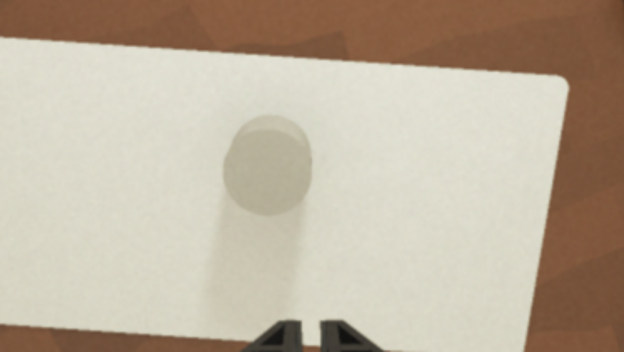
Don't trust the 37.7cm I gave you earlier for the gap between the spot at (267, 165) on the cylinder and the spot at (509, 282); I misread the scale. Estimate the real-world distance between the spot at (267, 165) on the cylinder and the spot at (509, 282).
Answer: 22.1cm
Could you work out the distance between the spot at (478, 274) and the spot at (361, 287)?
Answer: 9.1cm
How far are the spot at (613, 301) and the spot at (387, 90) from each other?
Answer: 24.8cm
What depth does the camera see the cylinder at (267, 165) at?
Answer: 44.5cm
